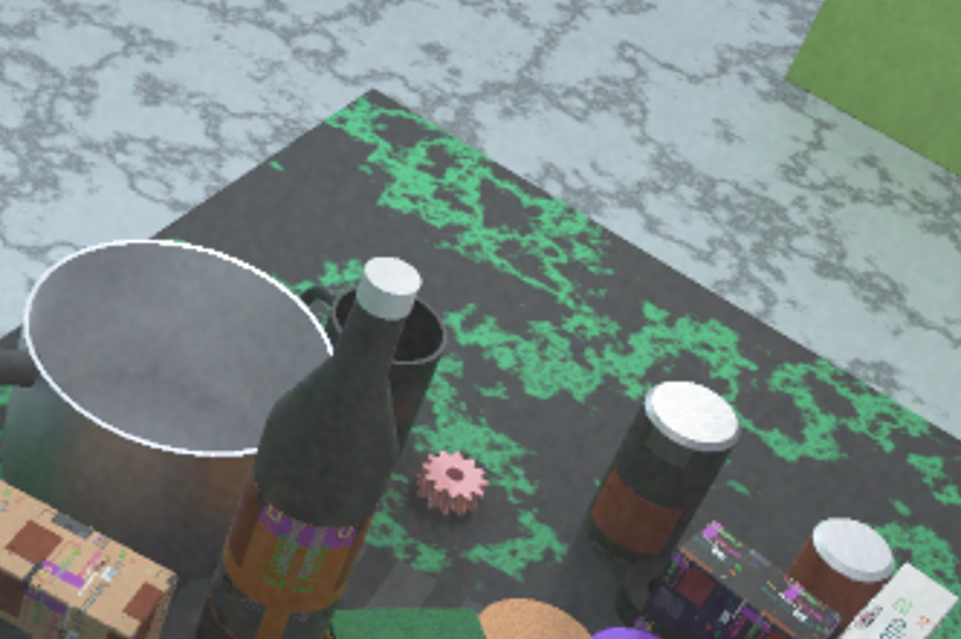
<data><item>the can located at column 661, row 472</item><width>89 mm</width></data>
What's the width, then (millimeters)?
89 mm
